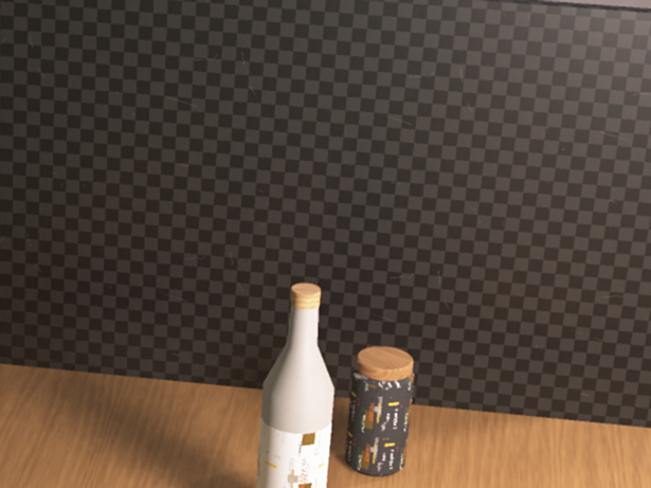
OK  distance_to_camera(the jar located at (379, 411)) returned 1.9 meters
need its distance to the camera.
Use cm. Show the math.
Distance = 190.0 cm (your figure)
Answer: 190.0 cm
